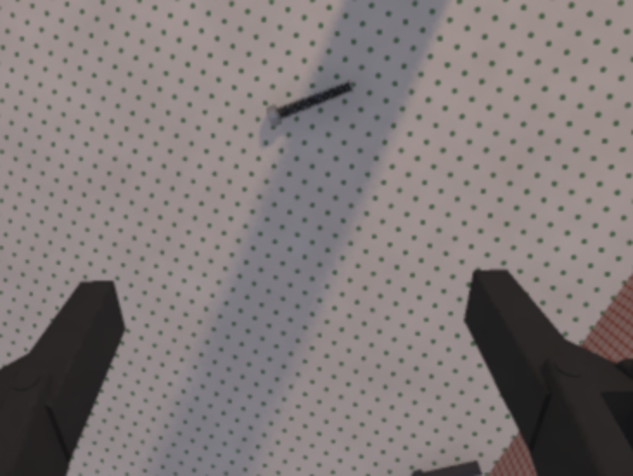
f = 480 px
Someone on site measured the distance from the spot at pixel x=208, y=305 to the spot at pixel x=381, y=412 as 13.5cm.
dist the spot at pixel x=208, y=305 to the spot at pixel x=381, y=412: 13.5cm
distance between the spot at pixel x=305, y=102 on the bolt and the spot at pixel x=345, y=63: 3.3cm
